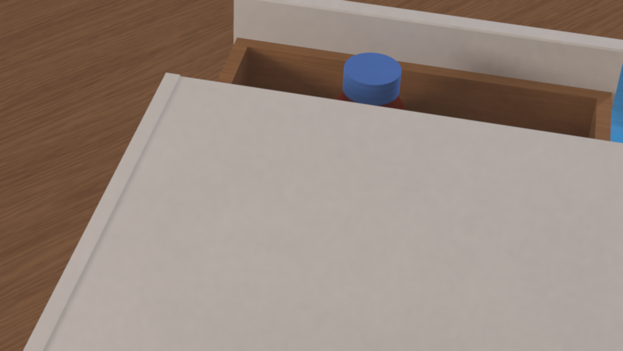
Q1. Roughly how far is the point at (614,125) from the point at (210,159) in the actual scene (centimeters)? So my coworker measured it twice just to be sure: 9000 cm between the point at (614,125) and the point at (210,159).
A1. It looks closer to 64.6 cm, so I'd double-check that 9000 cm.

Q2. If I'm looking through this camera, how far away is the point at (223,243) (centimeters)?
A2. 55 cm

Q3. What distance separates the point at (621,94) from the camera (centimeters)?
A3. 116.4 cm

